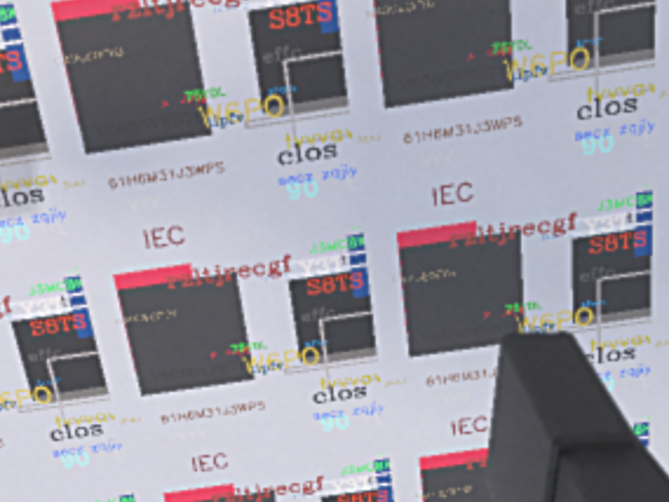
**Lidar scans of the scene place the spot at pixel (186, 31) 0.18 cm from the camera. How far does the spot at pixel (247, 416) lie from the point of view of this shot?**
0.217 m

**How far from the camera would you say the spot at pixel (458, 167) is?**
0.195 m

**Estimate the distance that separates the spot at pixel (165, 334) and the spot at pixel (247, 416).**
0.026 m

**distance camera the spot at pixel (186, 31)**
About 0.176 m, going by the photo. Is 0.18 cm a typo?

